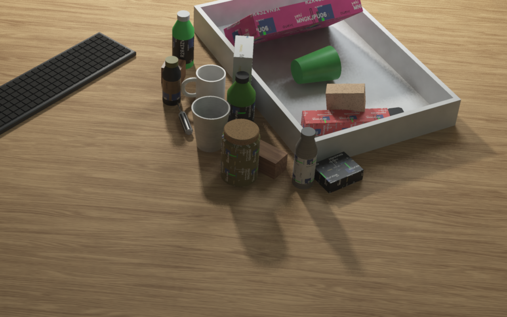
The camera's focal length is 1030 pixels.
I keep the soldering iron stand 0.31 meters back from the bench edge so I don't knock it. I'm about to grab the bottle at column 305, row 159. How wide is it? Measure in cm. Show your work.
Distance from the camera ~ 215.6 cm
Edges: (294, 156), (316, 159)
Span in the image = sqrt((316 - 294)**2 + (159 - 156)**2) = 22 px
Physical span = distance from the camera * span in the image / focal length = 215.6 * 22 / 1030 = 4.6 cm
